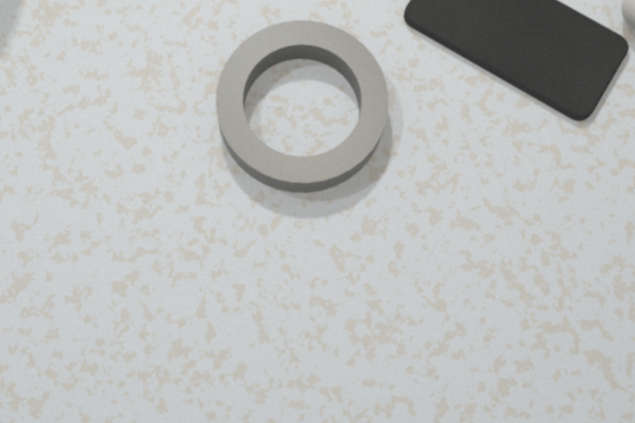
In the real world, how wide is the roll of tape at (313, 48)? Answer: About 109 millimetres.
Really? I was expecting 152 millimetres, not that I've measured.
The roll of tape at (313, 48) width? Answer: About 109 millimetres.
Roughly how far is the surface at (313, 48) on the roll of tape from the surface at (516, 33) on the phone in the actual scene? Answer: About 138 millimetres.
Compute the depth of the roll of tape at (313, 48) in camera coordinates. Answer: About 628 millimetres.
